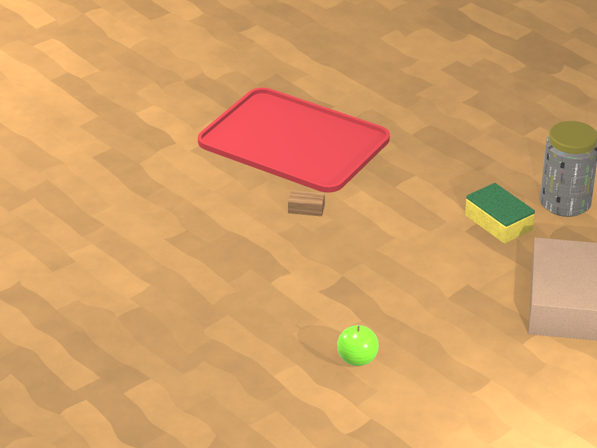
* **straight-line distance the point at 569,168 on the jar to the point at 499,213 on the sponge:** 0.13 metres
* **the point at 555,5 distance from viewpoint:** 3.4 metres
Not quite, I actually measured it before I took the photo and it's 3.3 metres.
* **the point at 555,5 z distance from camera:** 3.3 metres
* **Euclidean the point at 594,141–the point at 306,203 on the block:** 0.47 metres
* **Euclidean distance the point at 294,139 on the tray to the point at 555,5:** 0.69 metres
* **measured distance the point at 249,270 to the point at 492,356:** 0.41 metres
